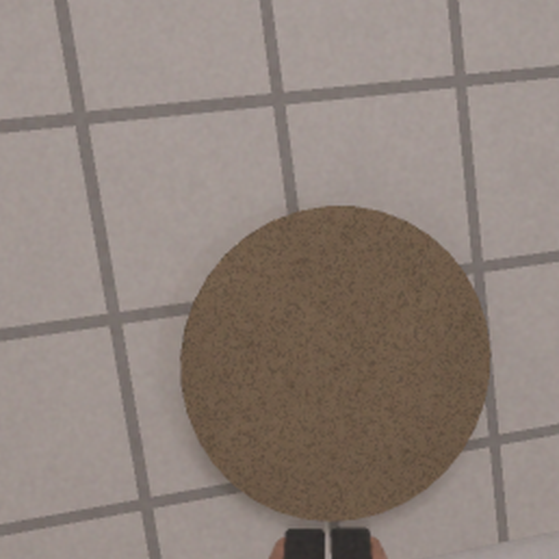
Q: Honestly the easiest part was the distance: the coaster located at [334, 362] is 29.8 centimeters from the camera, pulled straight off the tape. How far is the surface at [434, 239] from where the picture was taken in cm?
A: 30.7 centimeters.
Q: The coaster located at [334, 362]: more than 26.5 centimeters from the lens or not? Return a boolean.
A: True
